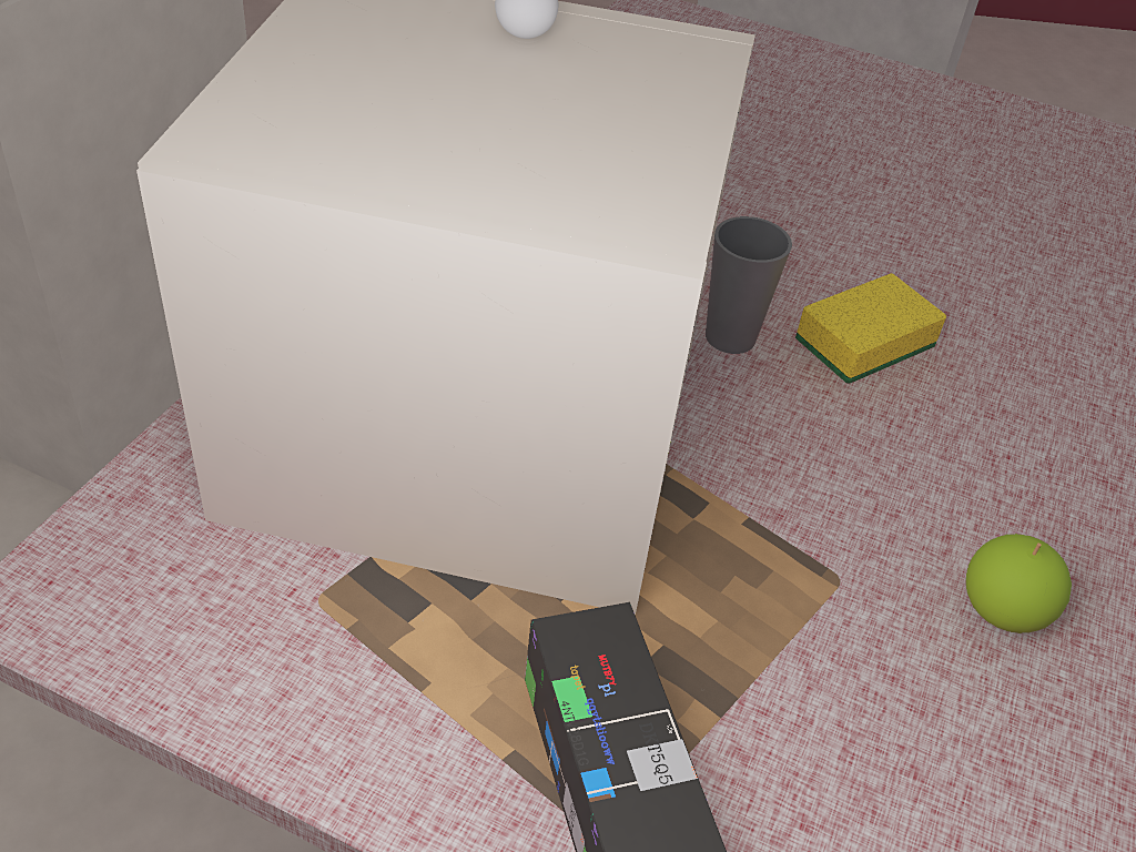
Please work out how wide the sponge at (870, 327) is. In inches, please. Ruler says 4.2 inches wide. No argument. 4.2 inches
